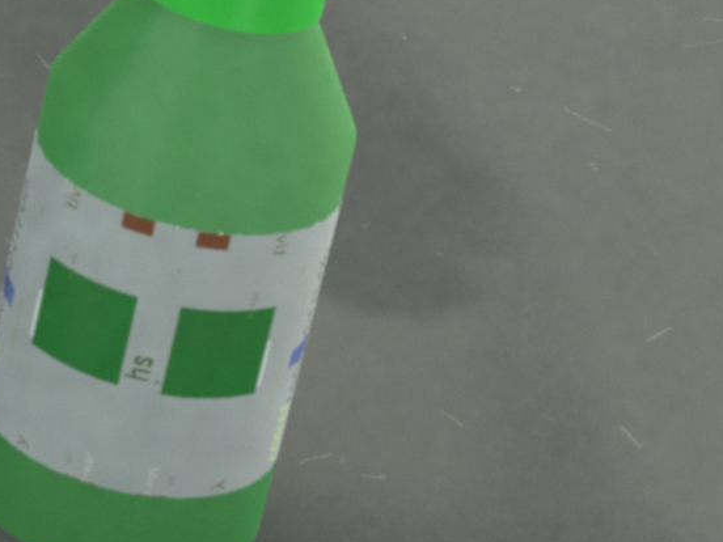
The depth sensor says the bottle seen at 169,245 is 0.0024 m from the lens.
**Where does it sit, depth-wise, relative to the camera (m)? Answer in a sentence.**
I think there's been a mix-up: it looks like 0.647 m, not 0.0024 m.

